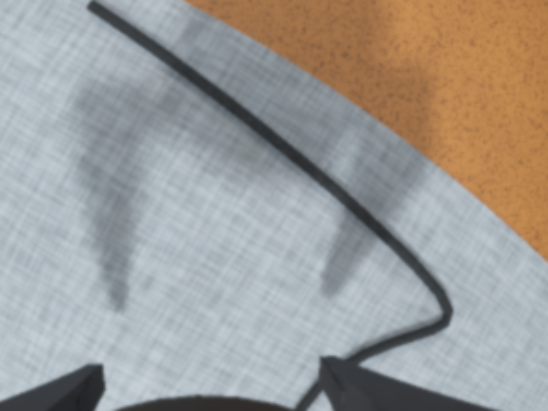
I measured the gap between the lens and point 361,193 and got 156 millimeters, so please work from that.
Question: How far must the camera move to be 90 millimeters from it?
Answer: 66 millimeters.

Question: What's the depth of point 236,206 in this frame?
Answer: 149 millimeters.

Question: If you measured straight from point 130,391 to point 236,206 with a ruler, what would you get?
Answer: 79 millimeters.

